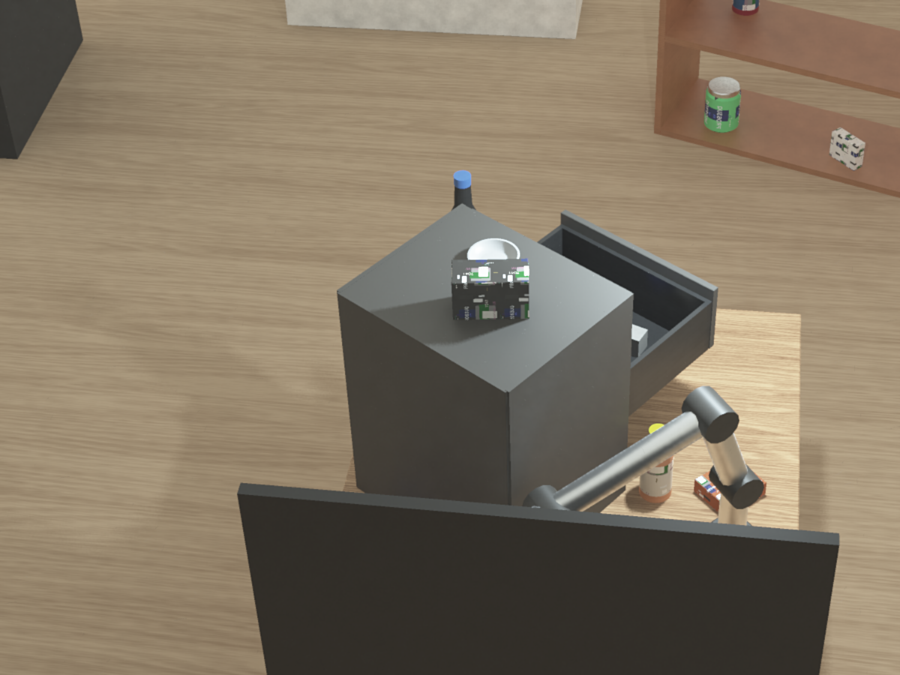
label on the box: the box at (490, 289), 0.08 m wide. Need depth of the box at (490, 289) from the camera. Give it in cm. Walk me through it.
True size = 8.0 cm (given)
Edge pixels: (451, 290), (528, 288)
Size in the image = √((528 - 451)² + (290 - 288)²) = 77 px
Focal length ≈ 1820 px
Depth = focal length · true size / size in the image = 1820 · 8.0 / 77 = 189.1 cm
